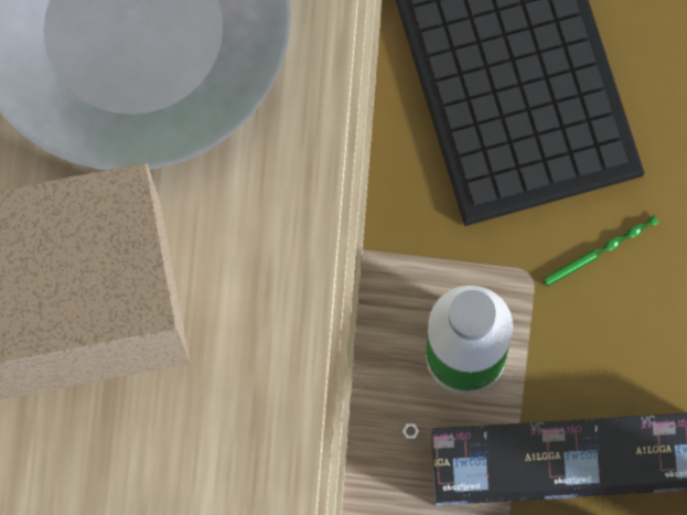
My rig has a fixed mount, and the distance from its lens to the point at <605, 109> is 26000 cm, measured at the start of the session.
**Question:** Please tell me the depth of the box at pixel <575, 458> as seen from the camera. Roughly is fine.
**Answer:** Around 162 cm

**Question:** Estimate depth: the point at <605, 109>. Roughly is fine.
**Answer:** Roughly 170 cm. The 26000 cm figure must have the wrong number or unit.

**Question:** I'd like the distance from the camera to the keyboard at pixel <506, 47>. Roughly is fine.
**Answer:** Around 172 cm

